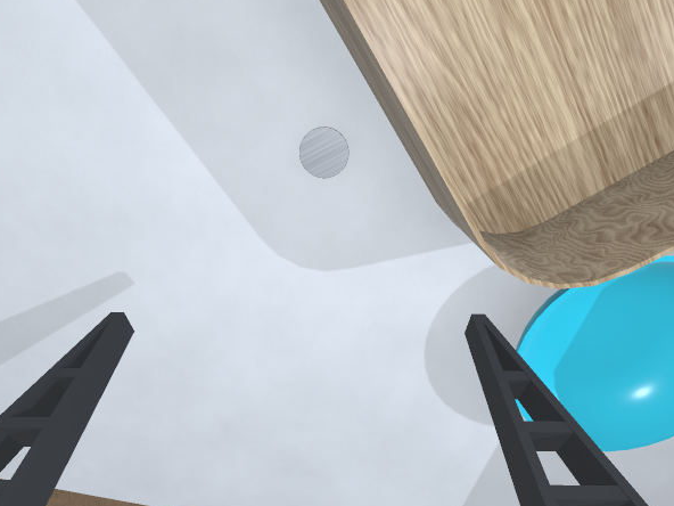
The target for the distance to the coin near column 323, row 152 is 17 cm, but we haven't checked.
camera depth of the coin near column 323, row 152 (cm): 18
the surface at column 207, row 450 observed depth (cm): 26
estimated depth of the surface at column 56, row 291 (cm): 21
